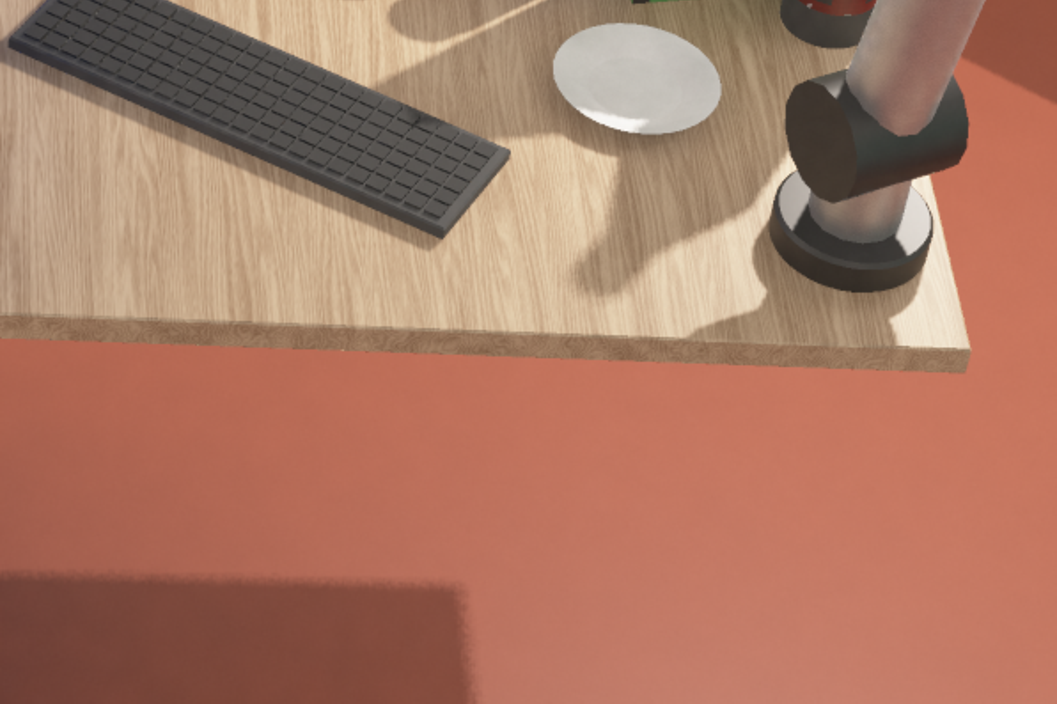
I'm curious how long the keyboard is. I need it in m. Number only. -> 0.43
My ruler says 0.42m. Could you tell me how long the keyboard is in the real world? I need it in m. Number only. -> 0.42
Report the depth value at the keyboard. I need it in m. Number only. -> 4.05
